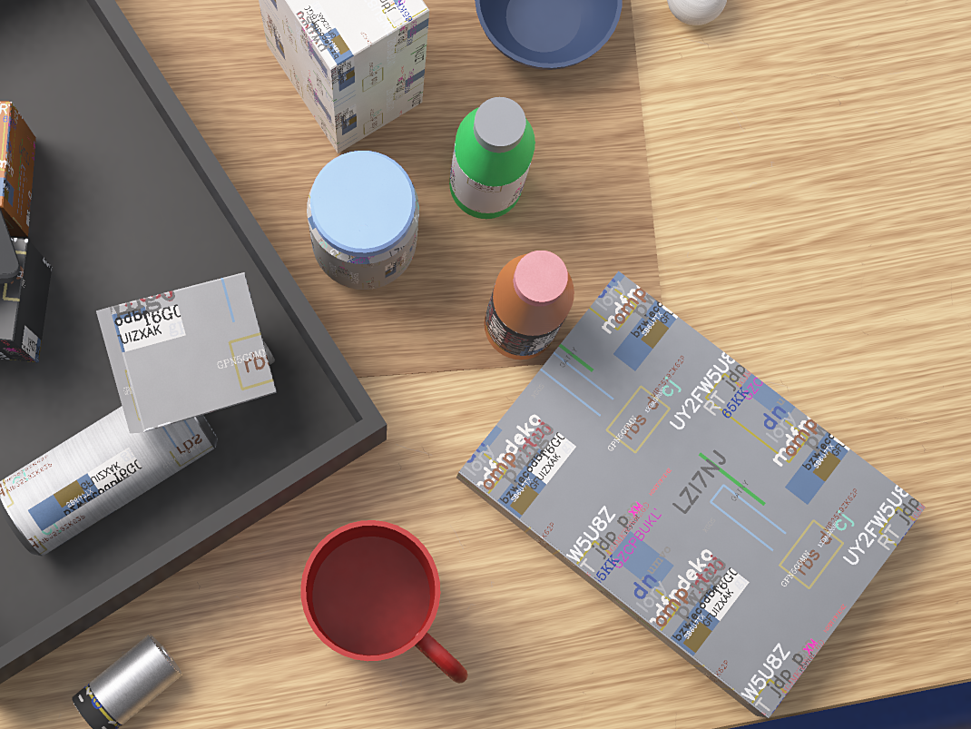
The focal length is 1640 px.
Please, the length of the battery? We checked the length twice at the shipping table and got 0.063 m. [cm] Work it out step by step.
Actual size ≈ 6.3 cm (as stated)
No estimate is needed, so the answer is 6.3 cm.
